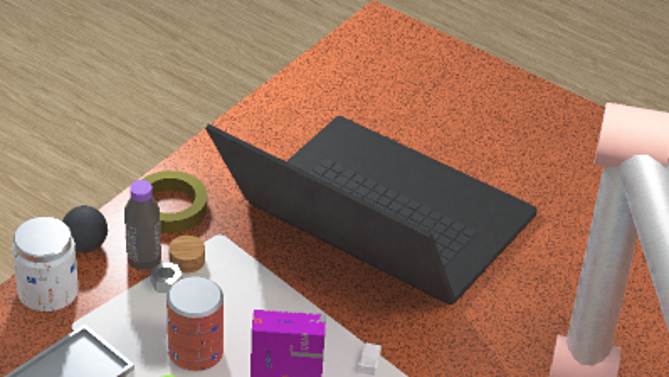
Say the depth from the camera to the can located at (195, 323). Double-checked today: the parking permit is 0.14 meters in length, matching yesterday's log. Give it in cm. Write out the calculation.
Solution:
True size ~ 12.4 cm
Opposite edges: (194, 278), (194, 371)
Size in the image = 371 - 278 = 93 px
Focal length ~ 1630 px
Depth = focal length * true size / size in the image = 1630 * 12.4 / 93 = 217.3 cm
